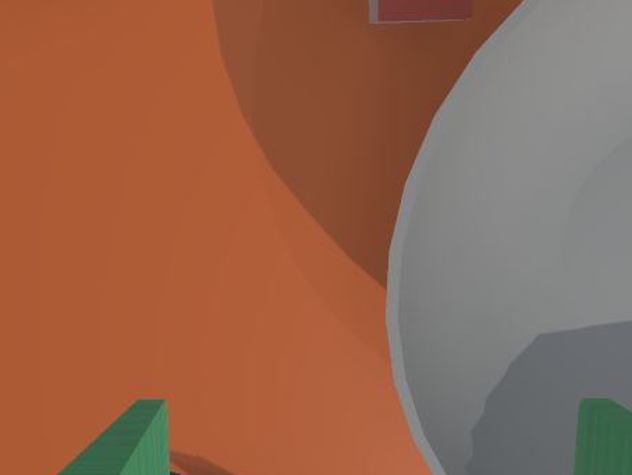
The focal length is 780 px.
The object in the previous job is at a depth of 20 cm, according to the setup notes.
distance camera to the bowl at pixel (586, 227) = 24 cm.
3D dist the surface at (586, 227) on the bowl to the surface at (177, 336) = 13 cm.
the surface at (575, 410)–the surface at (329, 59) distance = 13 cm.
